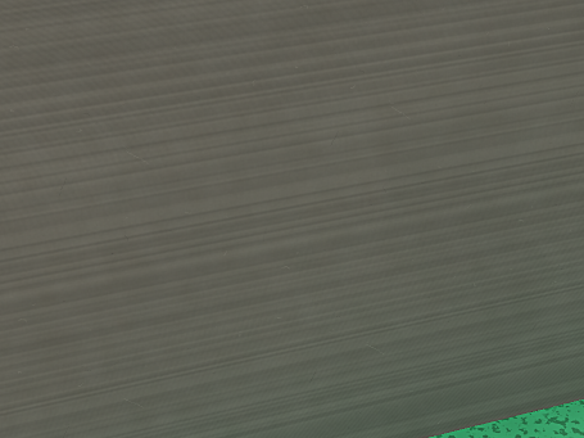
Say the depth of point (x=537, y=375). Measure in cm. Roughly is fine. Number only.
48
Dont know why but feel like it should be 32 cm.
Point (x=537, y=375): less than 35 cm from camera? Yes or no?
no
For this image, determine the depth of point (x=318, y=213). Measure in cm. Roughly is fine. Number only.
41
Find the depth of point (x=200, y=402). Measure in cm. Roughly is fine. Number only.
42
